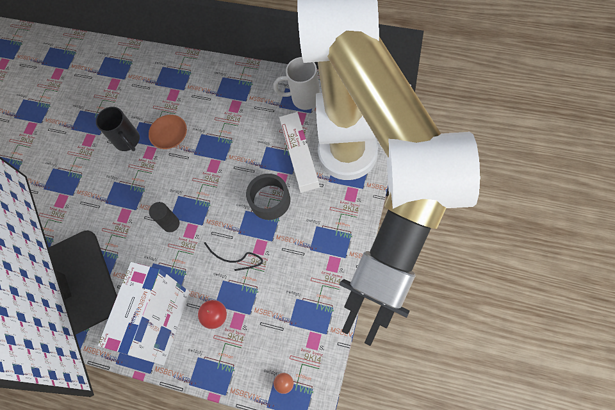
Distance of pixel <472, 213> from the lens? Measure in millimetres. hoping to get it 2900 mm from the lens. 1965 mm.
